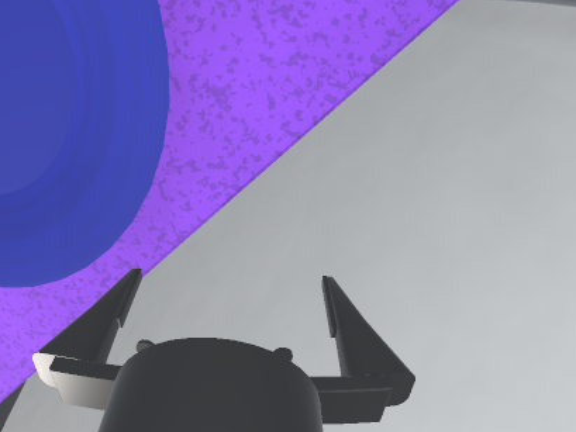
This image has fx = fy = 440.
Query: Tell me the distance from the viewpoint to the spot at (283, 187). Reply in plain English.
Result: Somewhere near 529 mm.
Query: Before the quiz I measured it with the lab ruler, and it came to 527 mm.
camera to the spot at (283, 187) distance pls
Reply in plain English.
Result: Depth: 527 mm.
